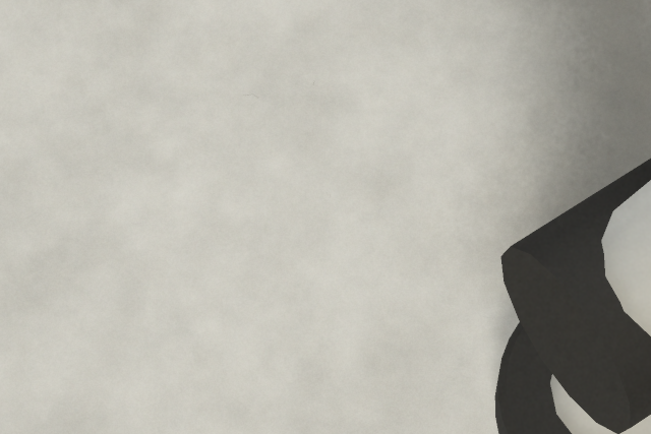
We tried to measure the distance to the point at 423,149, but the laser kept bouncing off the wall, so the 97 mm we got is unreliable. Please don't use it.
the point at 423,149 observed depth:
1264 mm.
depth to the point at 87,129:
1271 mm.
